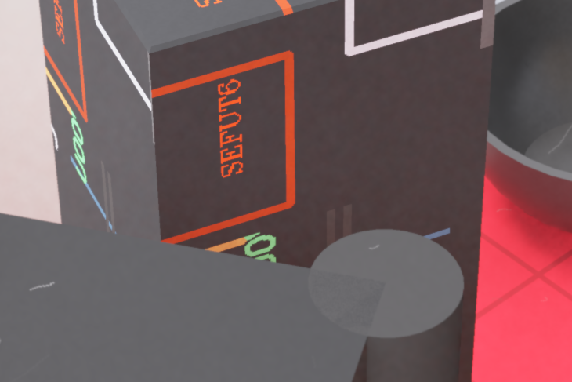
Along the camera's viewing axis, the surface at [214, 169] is 0.459 m out.
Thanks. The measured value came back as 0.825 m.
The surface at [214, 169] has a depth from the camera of 0.825 m.
